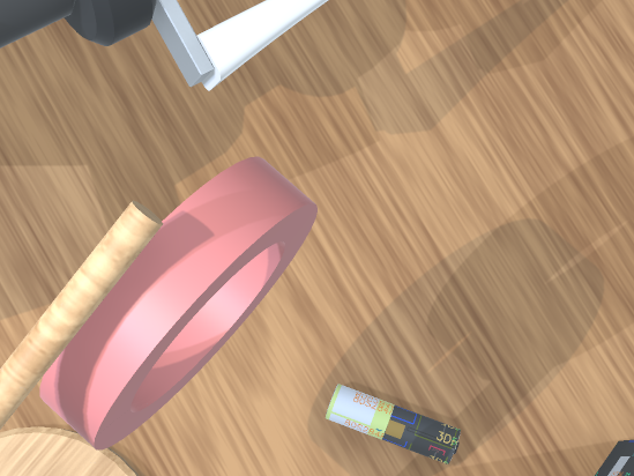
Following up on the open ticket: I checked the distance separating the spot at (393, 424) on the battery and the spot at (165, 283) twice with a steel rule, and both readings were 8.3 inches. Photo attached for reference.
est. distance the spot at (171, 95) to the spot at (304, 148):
2.3 inches.
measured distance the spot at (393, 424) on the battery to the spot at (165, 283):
8.3 inches.
